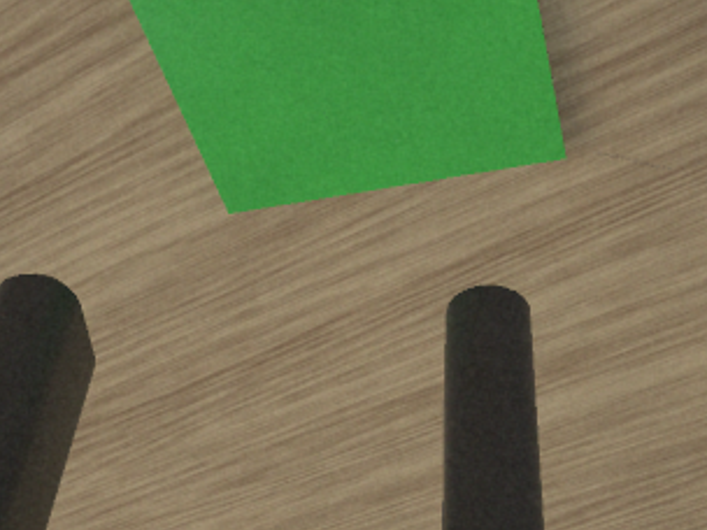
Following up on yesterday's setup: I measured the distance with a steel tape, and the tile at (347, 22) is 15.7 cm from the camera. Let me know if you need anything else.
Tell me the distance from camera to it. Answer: 15.7 cm
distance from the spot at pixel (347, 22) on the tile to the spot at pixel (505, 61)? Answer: 2.3 cm
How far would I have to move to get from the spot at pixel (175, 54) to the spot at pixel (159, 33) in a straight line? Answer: 0.4 cm
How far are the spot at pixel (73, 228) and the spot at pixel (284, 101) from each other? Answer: 4.7 cm
